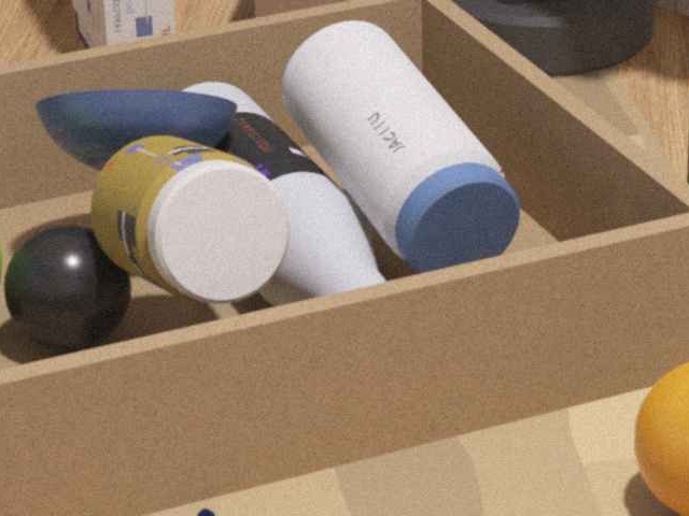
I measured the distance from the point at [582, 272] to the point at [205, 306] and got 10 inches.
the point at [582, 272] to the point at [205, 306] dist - 10 inches.
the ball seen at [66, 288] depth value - 55.5 inches.
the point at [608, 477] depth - 52.2 inches.
